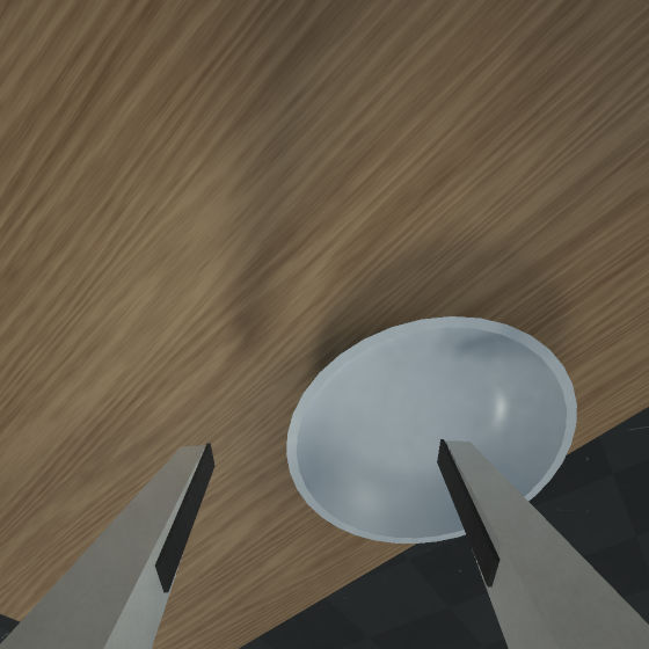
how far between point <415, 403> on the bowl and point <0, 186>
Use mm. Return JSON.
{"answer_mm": 136}
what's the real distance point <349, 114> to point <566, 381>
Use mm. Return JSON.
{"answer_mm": 94}
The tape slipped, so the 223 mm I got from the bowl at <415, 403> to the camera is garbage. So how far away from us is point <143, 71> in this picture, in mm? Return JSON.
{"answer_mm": 80}
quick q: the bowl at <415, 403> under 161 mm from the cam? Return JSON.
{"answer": true}
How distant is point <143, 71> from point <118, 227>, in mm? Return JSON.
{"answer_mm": 39}
